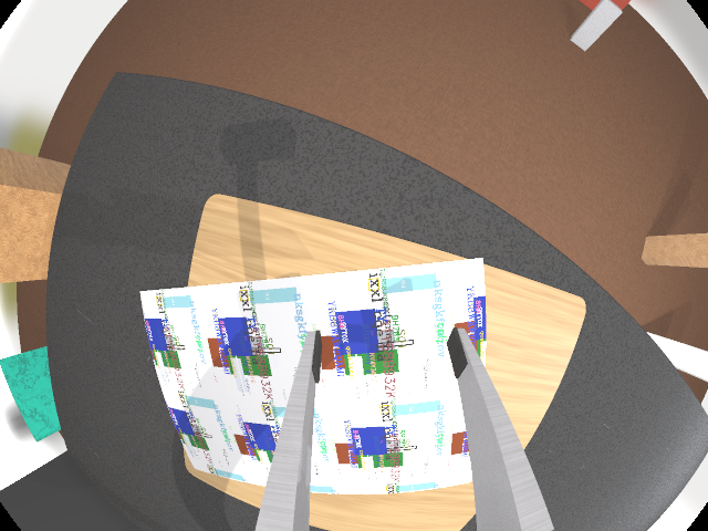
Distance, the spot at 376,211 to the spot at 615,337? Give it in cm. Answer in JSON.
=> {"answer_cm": 25.6}
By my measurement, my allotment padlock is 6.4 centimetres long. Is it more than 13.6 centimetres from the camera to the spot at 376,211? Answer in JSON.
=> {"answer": true}
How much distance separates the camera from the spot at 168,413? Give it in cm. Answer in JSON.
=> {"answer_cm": 20.1}
